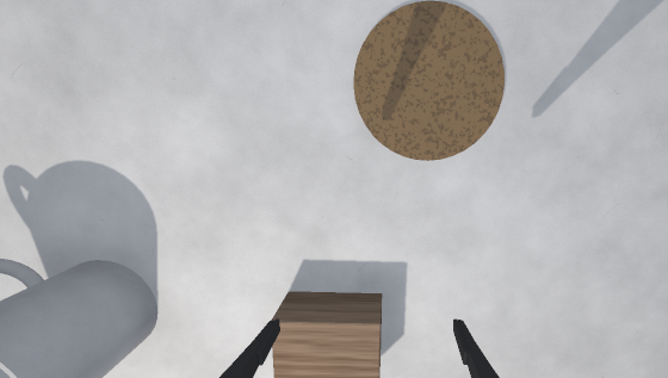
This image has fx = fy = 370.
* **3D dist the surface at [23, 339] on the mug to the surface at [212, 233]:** 117mm
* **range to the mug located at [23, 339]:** 230mm
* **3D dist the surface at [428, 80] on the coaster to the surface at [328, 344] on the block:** 193mm
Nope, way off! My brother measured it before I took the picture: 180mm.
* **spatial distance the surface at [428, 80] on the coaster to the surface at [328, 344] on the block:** 180mm
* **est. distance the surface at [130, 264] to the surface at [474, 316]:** 256mm
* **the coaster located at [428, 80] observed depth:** 236mm
